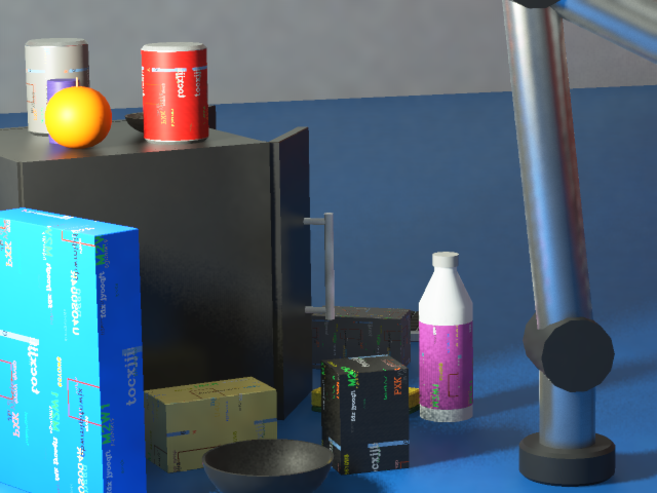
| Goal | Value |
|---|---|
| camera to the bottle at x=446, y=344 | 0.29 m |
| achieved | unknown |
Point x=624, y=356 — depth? 2.64 m
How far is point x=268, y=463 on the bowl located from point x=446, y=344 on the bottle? 0.31 m
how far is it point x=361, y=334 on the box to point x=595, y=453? 0.55 m
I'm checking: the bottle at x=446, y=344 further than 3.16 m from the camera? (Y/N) N
